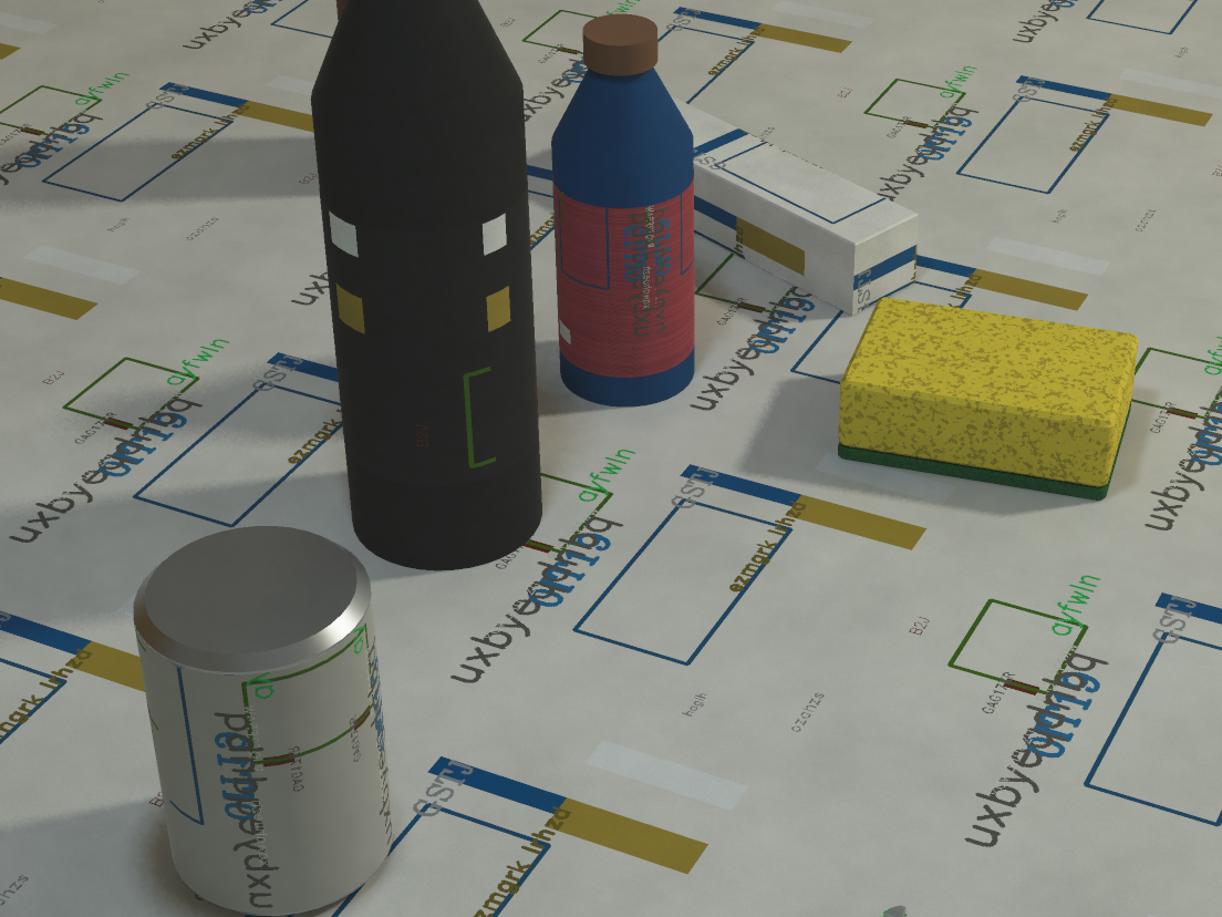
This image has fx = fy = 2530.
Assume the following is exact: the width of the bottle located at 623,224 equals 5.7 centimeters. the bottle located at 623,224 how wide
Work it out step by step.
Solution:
Real span ~ 5.7 cm (your figure)
No estimate is needed, so the answer is 5.7 cm.
